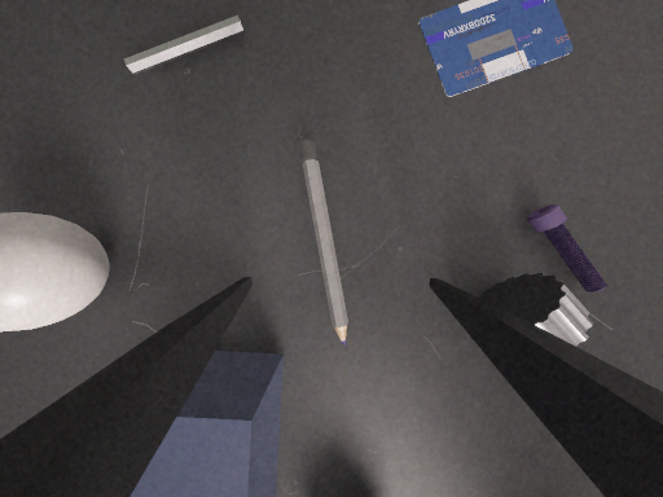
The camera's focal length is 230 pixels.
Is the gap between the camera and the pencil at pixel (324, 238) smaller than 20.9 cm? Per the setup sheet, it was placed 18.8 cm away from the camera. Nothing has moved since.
yes
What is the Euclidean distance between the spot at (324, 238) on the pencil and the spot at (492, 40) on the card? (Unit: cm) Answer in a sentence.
Measured point to point, the spot at (324, 238) on the pencil and the spot at (492, 40) on the card are 22.7 cm apart.
